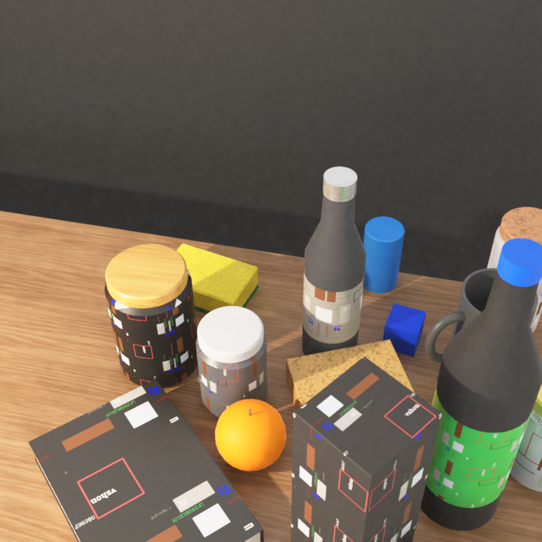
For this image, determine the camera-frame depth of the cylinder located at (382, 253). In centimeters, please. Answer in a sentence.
I'd estimate 88 cm.
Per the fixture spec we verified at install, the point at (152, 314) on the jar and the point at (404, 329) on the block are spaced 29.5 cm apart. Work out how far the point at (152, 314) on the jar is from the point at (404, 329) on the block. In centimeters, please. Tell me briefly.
29.5 cm, as you mentioned.
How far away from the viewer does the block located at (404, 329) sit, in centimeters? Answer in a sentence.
The camera is 91.4 cm from the block located at (404, 329).
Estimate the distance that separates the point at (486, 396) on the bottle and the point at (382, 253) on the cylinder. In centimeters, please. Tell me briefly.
35.4 cm
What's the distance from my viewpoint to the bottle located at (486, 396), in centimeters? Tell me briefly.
Depth: 63.3 cm.
